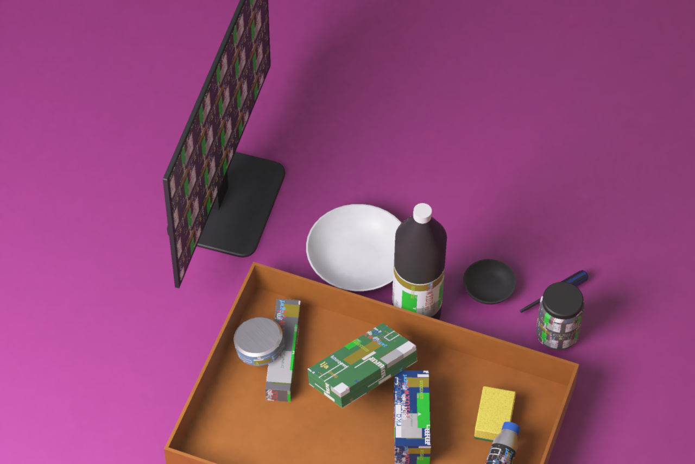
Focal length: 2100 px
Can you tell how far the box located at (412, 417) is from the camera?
3.53m
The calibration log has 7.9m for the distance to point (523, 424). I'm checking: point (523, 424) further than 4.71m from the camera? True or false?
True
